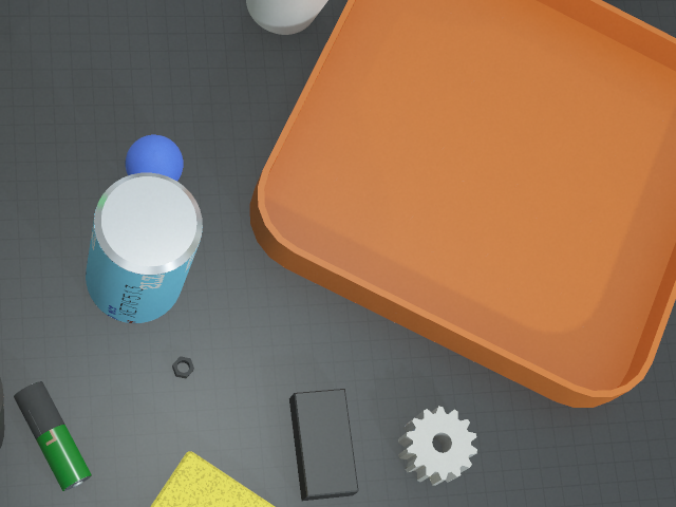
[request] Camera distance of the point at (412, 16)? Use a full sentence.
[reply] Seen from the camera, the point at (412, 16) lies at a depth of 1.101 m.
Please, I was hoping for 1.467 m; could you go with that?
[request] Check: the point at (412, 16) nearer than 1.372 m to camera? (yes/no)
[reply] Yes
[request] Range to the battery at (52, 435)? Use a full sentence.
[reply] In camera coordinates, the battery at (52, 435) has a depth of 0.931 m.
